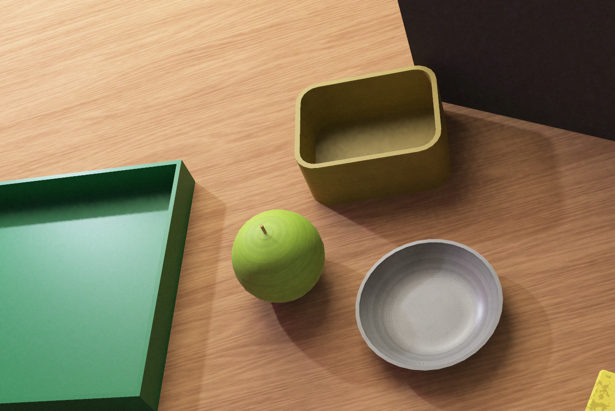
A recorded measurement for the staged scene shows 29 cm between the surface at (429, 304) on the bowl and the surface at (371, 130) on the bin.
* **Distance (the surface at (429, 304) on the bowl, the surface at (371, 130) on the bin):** 29 cm
